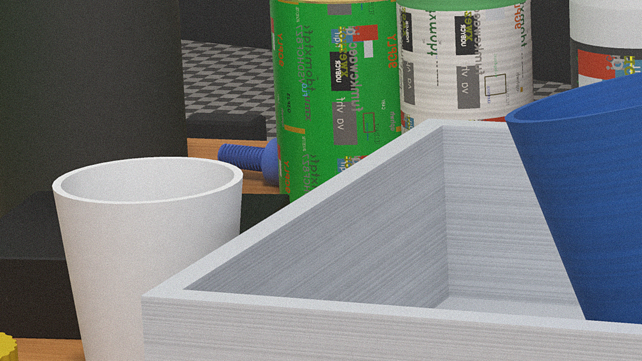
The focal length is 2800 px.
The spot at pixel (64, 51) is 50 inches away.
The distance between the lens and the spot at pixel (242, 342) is 35.7 inches.
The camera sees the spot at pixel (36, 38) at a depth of 50.1 inches.
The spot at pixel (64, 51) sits 50 inches from the camera.
